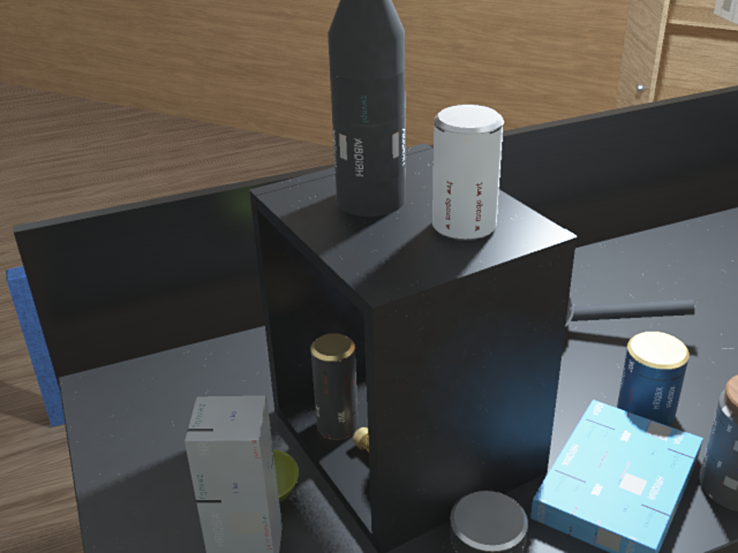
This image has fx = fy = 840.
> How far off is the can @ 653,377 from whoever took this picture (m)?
The distance between the lens and the can @ 653,377 is 1.034 meters.
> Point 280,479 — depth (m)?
The camera is separated from point 280,479 by 1.022 meters.
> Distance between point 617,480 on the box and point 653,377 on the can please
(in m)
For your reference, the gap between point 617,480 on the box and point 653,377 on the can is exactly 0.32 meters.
The Euclidean distance from point 617,480 on the box to point 653,377 on the can measures 0.32 meters.
